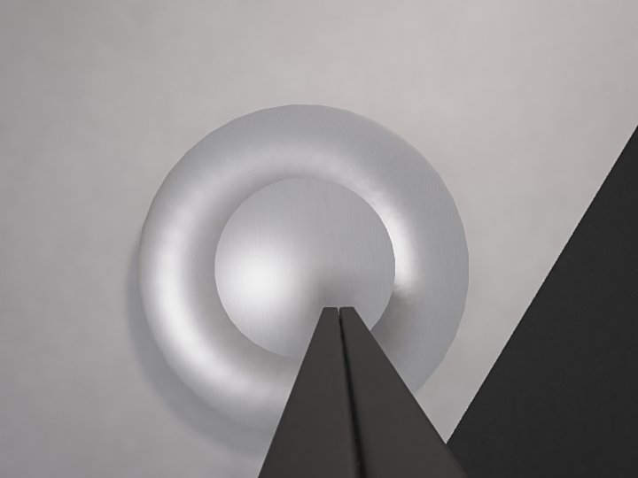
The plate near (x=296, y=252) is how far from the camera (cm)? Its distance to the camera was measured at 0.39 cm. That 0.39 cm doesn't fit this picture. I'd estimate 20.3 cm.
